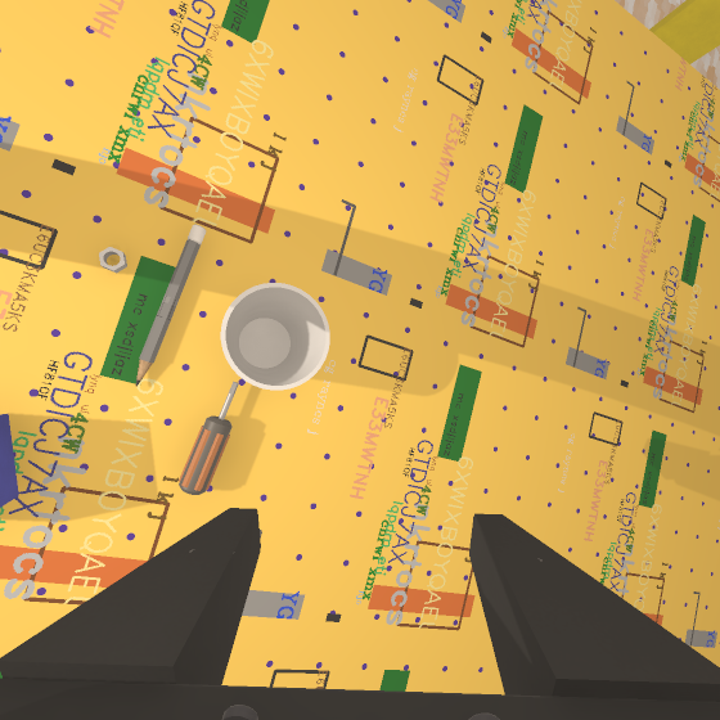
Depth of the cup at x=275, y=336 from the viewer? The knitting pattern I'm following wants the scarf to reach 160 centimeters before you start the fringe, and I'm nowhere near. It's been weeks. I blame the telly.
33 centimeters.

